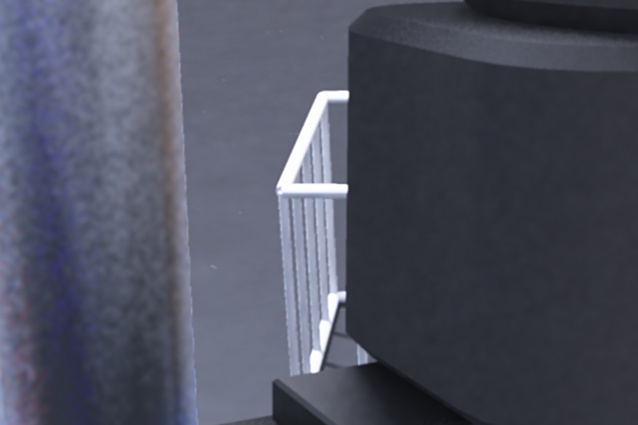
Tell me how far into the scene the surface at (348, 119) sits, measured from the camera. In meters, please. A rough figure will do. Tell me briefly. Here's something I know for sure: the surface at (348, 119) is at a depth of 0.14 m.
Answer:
Depth: 0.14 m.
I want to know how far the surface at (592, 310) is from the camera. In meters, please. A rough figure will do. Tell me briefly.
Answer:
0.12 m from the camera.
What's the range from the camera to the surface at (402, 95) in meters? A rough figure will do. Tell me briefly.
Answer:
The depth is 0.13 m.
